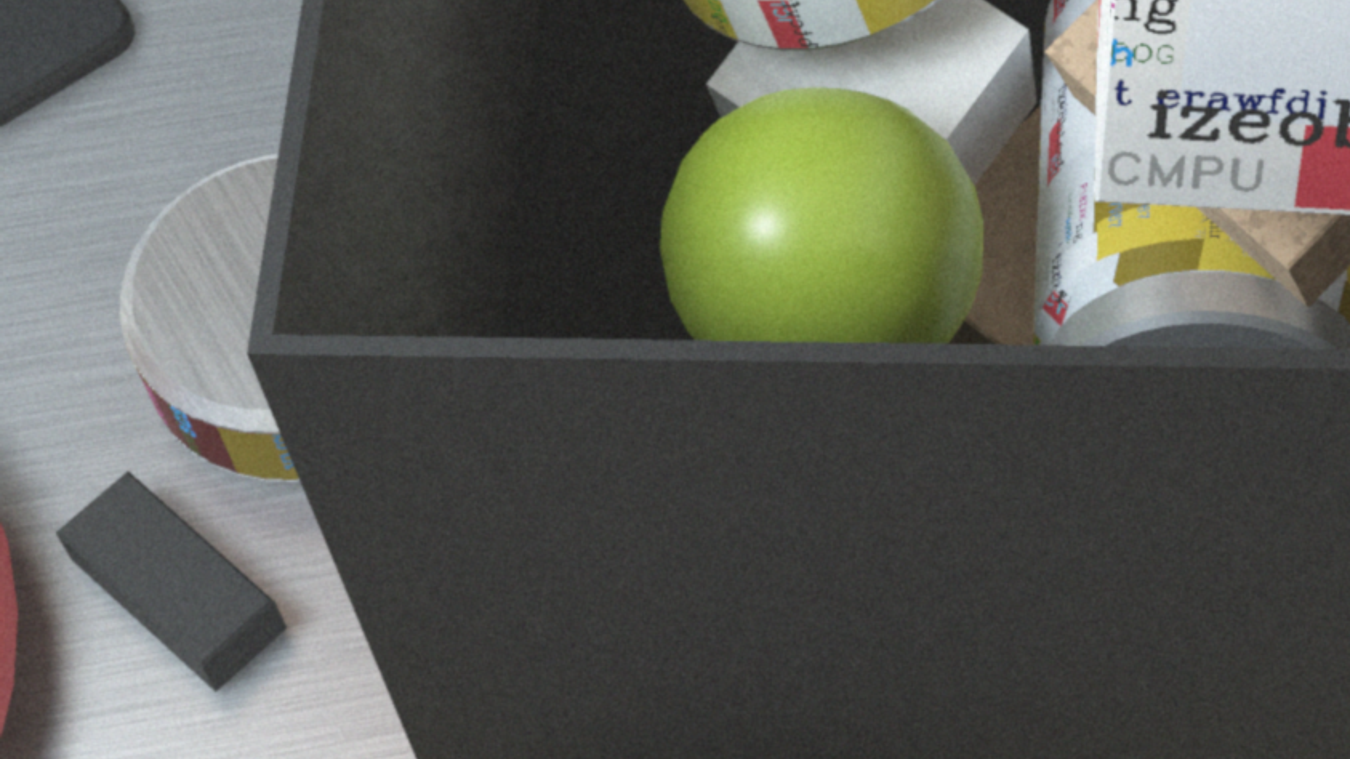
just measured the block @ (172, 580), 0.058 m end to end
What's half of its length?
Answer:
0.029 m
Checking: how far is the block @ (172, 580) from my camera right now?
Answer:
roughly 0.803 m
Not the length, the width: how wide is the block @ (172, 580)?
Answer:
roughly 0.026 m
